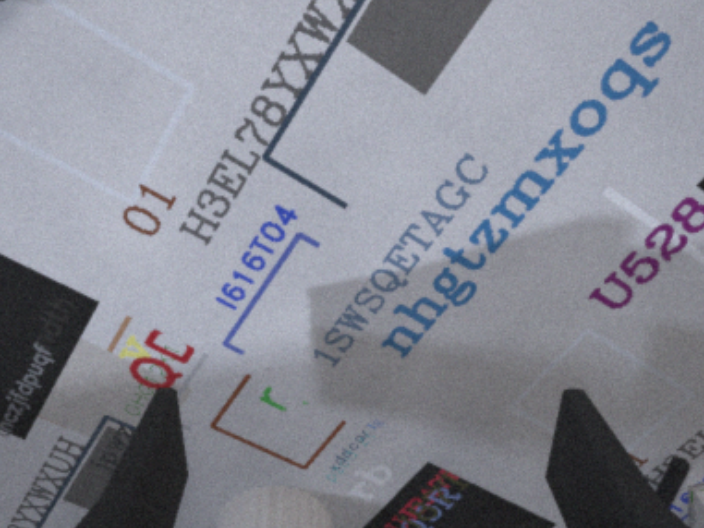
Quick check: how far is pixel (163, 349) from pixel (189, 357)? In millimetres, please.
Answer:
7 mm.
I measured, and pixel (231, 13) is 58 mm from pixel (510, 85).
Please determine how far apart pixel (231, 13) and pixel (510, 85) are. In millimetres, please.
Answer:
58 mm.
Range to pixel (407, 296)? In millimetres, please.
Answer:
153 mm.
